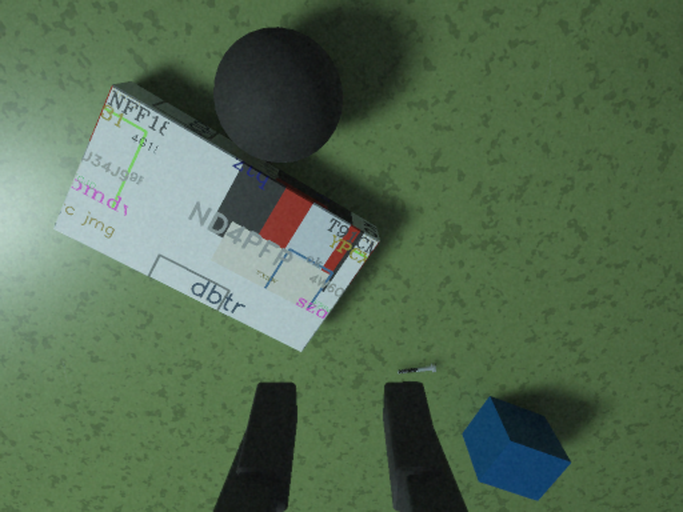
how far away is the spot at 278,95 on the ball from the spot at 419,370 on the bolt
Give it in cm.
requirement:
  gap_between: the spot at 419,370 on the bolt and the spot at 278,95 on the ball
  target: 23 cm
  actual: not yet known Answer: 19.5 cm.
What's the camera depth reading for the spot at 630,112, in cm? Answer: 24.2 cm.
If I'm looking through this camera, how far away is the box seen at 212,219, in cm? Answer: 23.6 cm.
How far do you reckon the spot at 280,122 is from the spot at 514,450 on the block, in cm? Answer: 23.4 cm.
